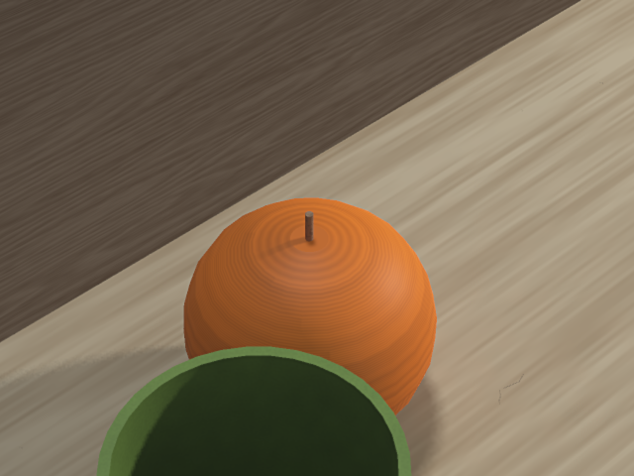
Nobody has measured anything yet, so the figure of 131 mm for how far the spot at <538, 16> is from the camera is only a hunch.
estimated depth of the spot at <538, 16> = 1958 mm
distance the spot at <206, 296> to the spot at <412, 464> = 91 mm
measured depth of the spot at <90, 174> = 1711 mm
